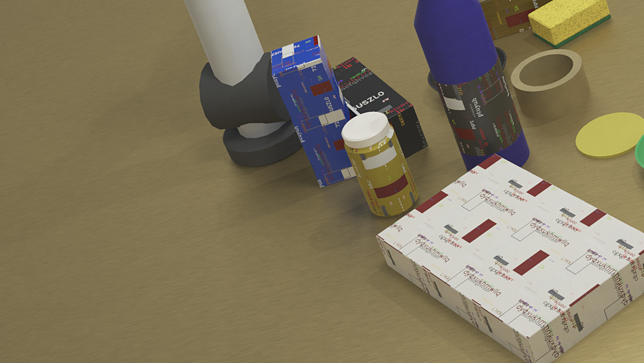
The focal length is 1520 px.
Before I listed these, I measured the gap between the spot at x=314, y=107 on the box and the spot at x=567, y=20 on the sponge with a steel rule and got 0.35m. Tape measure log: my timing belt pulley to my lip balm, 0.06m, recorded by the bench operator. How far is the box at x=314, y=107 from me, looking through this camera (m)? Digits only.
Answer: 1.75
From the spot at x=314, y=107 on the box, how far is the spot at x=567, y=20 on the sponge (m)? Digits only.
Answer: 0.35
